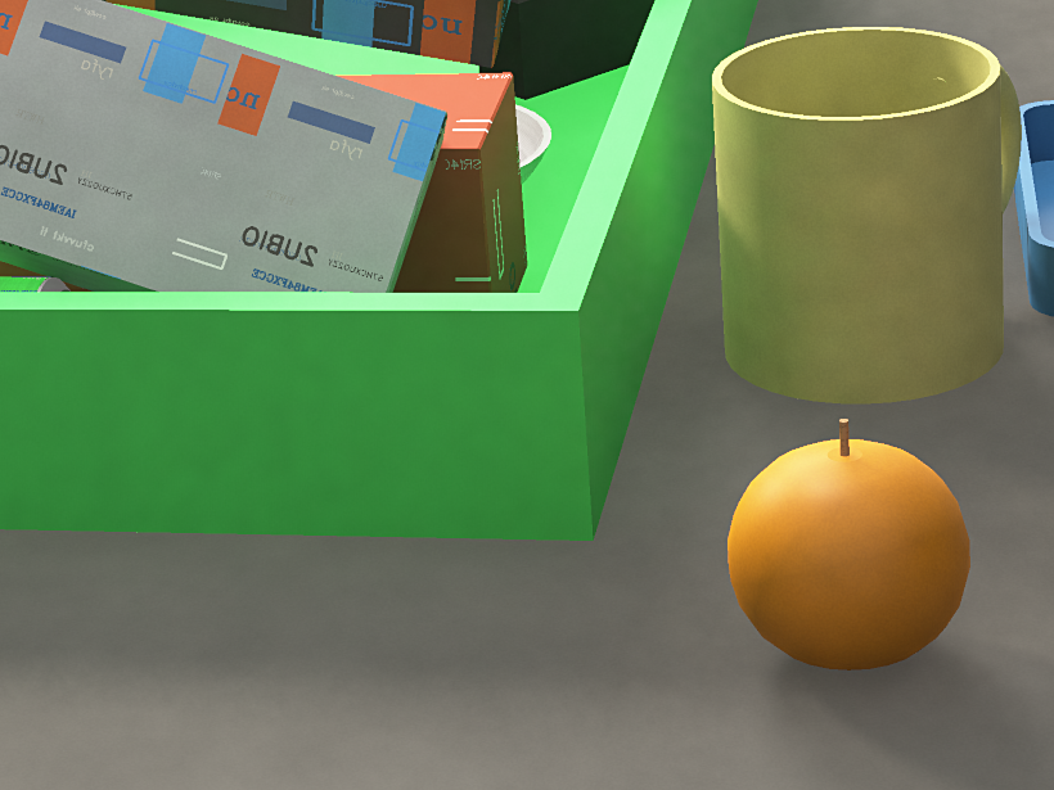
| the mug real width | 92 millimeters |
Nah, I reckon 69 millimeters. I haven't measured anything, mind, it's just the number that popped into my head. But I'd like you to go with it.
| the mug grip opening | 92 millimeters |
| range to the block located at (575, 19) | 1366 millimeters |
